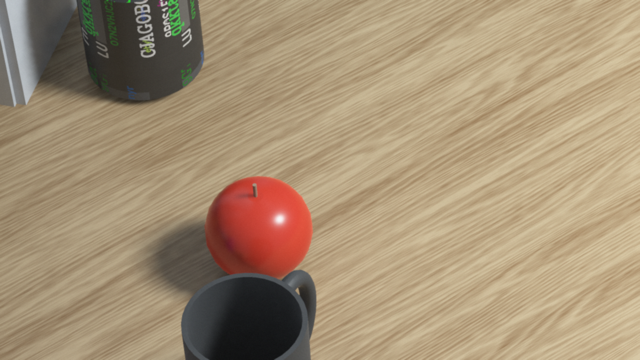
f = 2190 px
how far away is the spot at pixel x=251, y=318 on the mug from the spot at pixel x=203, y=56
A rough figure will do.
Taking depth into account, the spot at pixel x=251, y=318 on the mug and the spot at pixel x=203, y=56 are 0.3 m apart.
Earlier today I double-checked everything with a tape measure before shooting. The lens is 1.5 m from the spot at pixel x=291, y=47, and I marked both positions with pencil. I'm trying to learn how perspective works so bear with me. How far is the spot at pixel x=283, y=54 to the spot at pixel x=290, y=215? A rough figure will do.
Measured in 3D, the distance from the spot at pixel x=283, y=54 to the spot at pixel x=290, y=215 is 0.2 m.
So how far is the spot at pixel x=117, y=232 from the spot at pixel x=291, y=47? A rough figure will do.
Straight-line distance, the spot at pixel x=117, y=232 to the spot at pixel x=291, y=47: 0.2 m.
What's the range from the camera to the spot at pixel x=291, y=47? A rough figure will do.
The range from the camera to the spot at pixel x=291, y=47 is 1.5 m.
